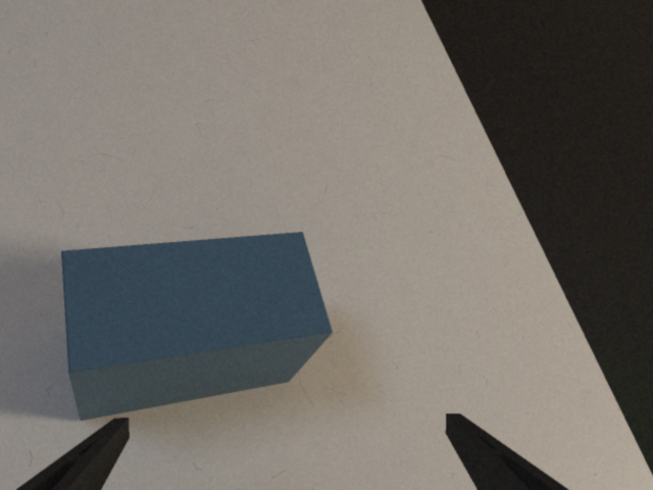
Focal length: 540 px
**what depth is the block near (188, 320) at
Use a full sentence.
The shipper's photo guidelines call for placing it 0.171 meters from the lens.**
The z-distance from the camera to the block near (188, 320) is 0.191 meters.

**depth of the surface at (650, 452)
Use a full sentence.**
The surface at (650, 452) sits 1.405 meters from the camera.

